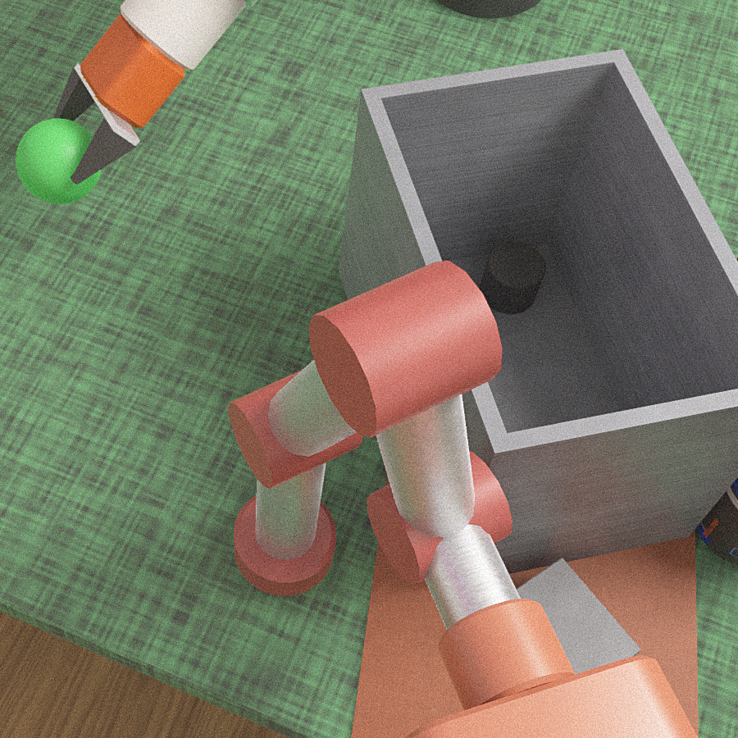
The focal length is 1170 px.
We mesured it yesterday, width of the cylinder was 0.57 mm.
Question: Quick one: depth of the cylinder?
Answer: I'd say 970 mm.

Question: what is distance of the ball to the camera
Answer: Around 888 mm.

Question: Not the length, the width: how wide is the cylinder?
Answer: It looks closer to 46 mm, so I'd double-check that 0.57 mm.

